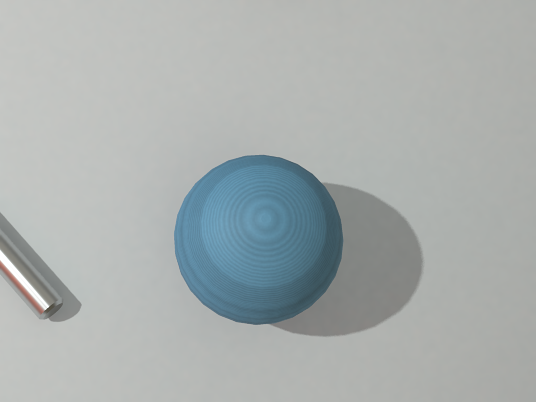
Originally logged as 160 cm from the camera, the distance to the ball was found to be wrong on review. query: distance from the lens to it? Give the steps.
Physical size ~ 5.4 cm
Opposite edges: (198, 299), (318, 179)
Size in the image = sqrt((318 - 198)**2 + (299 - 179)**2) = 170 px
Focal length ~ 710 px
Depth = focal length * physical size / size in the image = 710 * 5.4 / 170 = 22.6 cm
